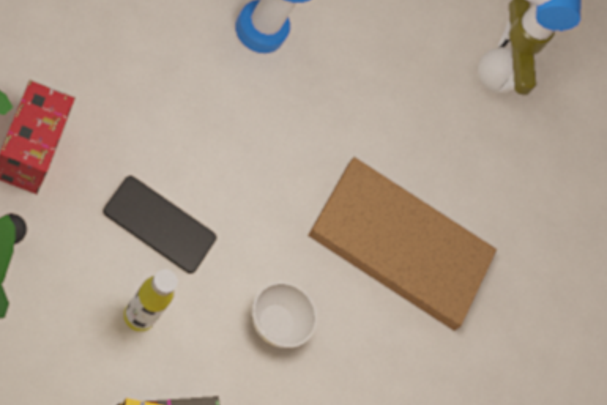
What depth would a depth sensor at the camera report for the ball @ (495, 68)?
221 centimetres
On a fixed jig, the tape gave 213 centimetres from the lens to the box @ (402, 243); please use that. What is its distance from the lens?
213 centimetres
